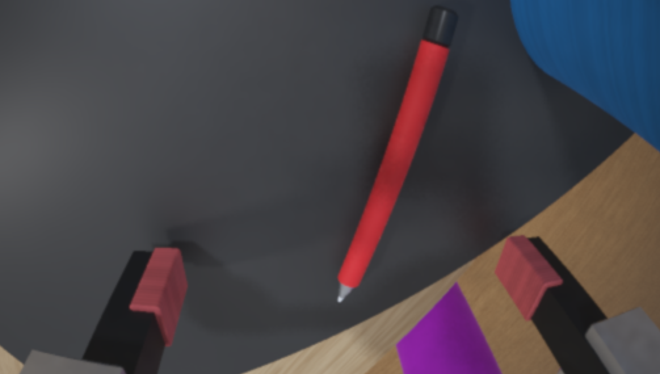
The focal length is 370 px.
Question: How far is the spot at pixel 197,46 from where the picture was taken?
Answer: approx. 8.2 centimetres

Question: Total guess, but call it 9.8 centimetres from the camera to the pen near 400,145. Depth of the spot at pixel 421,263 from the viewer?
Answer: approx. 12.5 centimetres

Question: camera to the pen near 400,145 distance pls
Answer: approx. 9.4 centimetres

